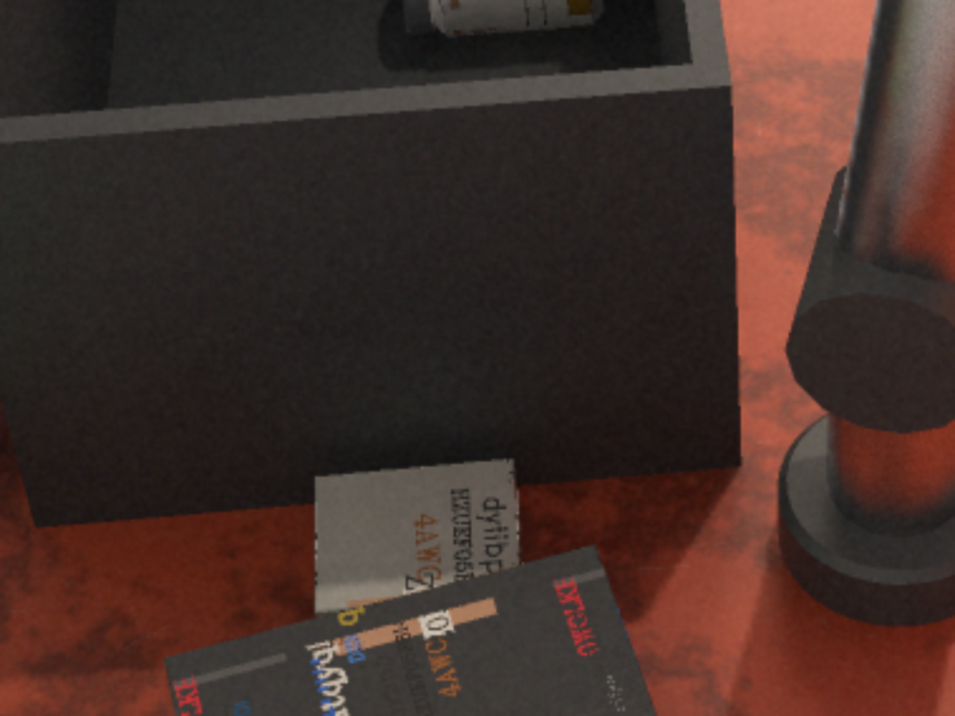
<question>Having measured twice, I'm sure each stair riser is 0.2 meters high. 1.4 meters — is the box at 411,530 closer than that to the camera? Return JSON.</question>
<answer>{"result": true}</answer>
